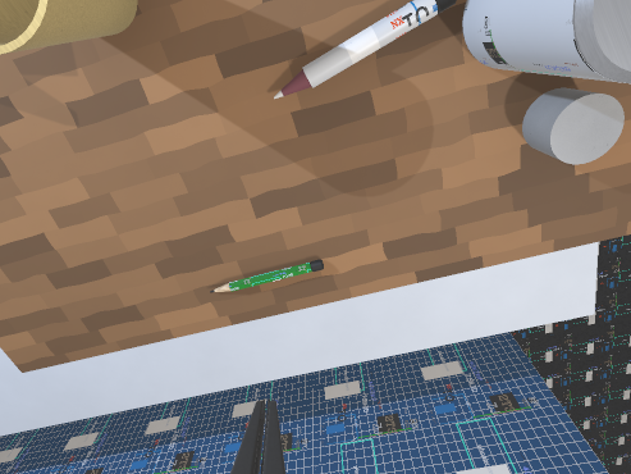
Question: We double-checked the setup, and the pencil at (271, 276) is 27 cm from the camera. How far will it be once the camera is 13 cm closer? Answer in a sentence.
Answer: It works out to 14 cm.

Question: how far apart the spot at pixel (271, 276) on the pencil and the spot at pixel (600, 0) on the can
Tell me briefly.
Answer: Straight line: 22.2 cm.

